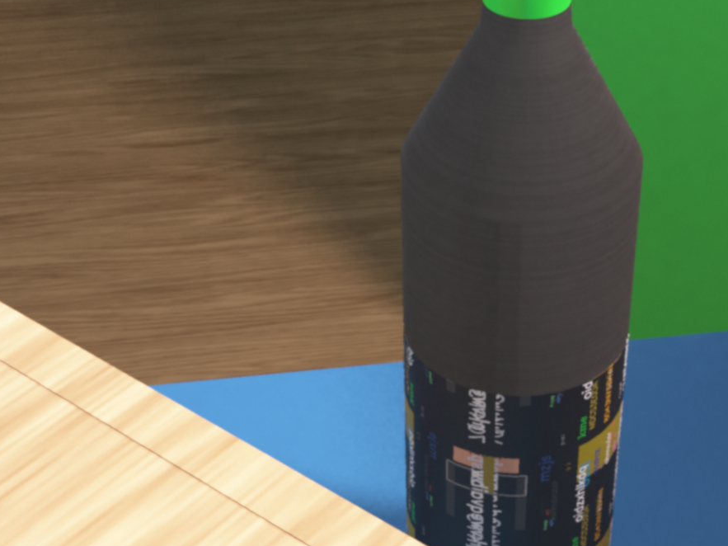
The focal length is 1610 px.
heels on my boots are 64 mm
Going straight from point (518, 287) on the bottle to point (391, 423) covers 264 mm.
